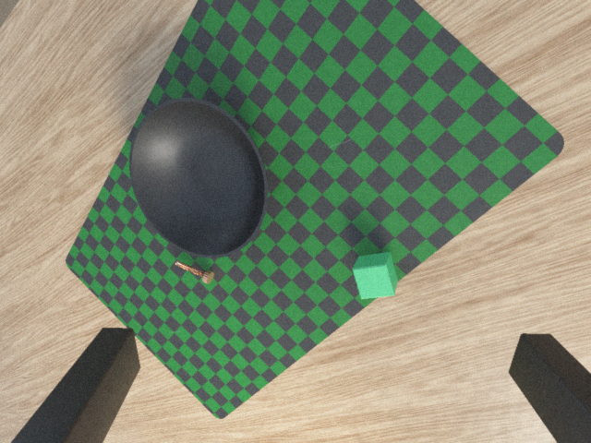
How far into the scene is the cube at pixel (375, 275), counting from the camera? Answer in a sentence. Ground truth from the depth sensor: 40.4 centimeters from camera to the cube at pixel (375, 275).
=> That's 40.4 centimeters.
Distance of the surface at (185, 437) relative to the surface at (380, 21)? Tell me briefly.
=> Straight line: 74.1 centimeters.
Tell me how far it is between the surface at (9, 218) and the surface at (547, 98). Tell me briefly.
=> Straight line: 82.6 centimeters.
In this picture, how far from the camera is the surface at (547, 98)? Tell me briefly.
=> 33.3 centimeters.
